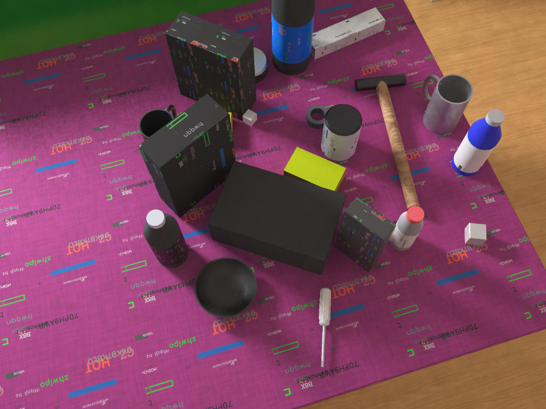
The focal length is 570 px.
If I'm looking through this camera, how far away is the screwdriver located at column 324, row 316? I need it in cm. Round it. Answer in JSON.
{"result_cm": 104}

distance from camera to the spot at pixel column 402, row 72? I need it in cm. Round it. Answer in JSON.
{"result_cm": 129}

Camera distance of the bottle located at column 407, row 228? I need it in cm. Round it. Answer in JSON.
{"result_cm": 102}

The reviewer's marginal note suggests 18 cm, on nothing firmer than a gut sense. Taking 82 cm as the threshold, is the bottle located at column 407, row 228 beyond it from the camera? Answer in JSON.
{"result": true}

